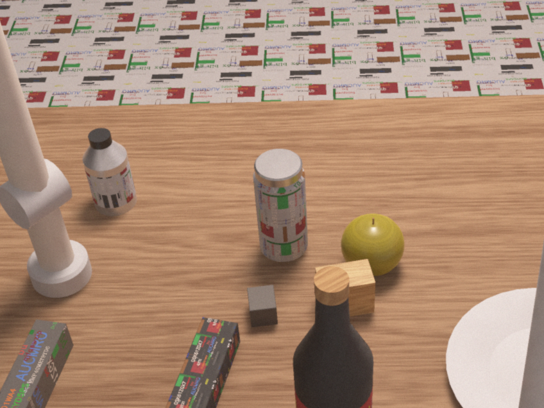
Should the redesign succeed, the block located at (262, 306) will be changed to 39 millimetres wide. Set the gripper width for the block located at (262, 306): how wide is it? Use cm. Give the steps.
Distance from the camera ≈ 110.9 cm
Edges: (249, 307), (275, 304)
Span in the image = sqrt((275 - 249)^2 + (307 - 304)^2) = 26 px
Focal length ≈ 910 px
Physical span = distance from the camera * span in the image / focal length = 110.9 * 26 / 910 = 3.2 cm
